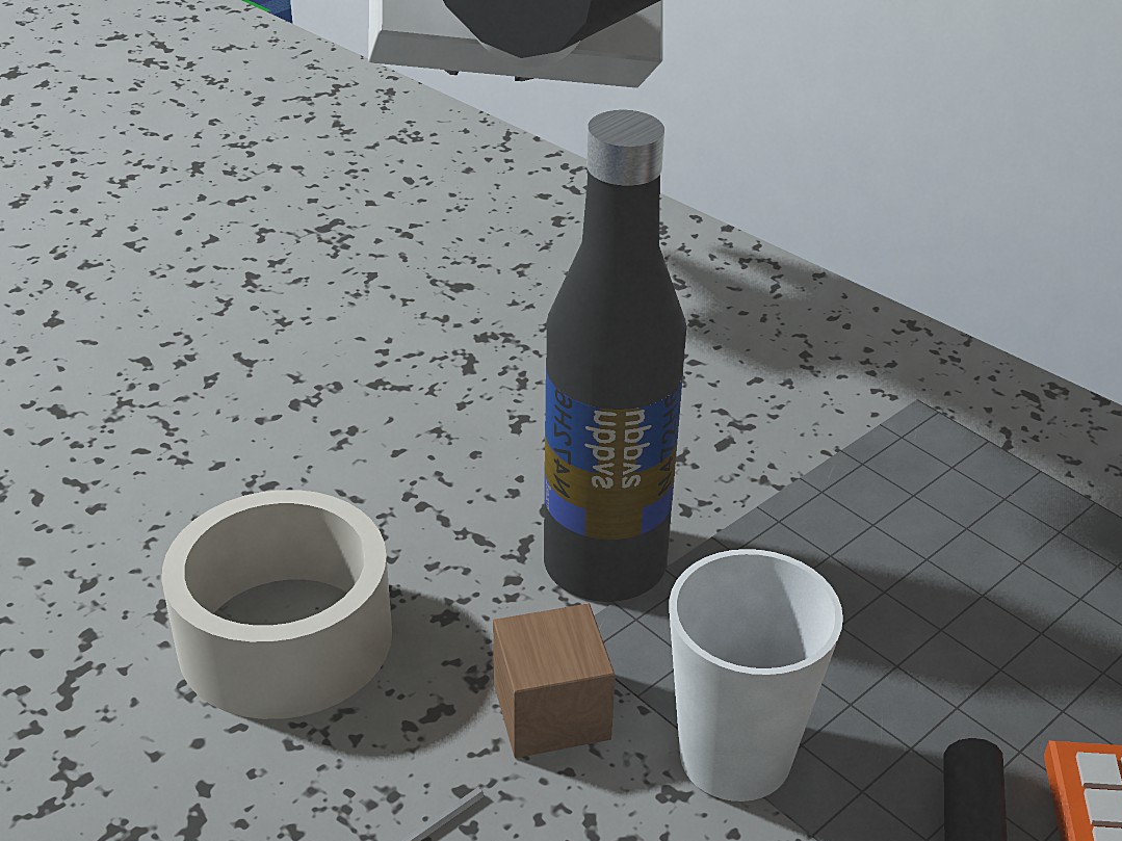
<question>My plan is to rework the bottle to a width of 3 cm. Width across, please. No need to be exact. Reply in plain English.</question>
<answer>It measures about 6 cm.</answer>
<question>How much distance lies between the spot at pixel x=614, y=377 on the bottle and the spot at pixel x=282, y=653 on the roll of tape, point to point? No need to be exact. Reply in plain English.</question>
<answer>Around 18 cm, point to point.</answer>
